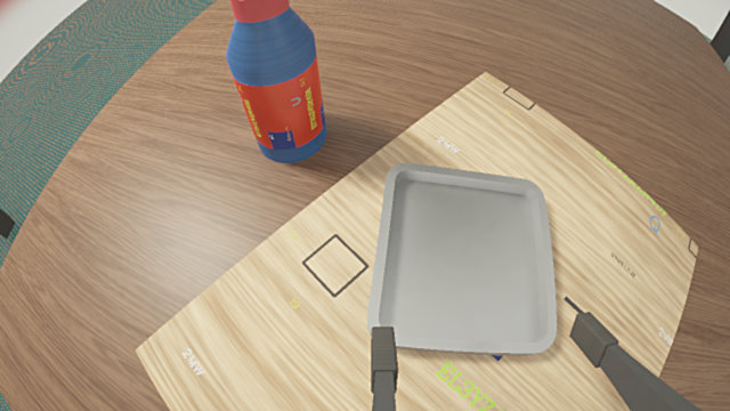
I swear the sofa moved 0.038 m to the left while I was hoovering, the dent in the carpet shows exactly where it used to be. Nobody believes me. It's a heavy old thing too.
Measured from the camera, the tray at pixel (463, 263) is 0.184 m away.
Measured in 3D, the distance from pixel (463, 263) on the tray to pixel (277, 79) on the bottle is 0.145 m.
